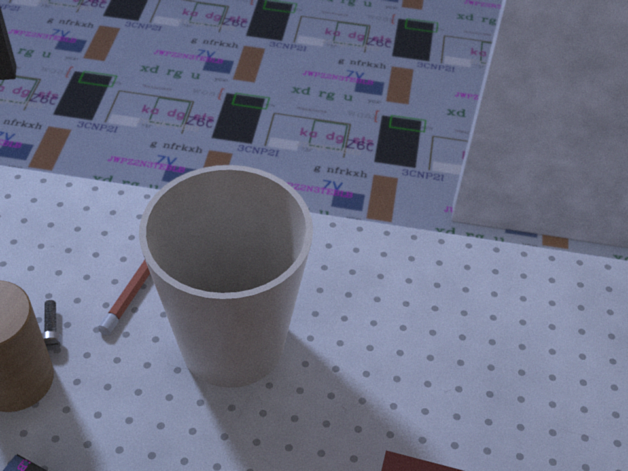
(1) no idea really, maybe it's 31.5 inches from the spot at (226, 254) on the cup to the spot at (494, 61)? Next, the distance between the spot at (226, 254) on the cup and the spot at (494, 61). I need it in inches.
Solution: 42.6 inches
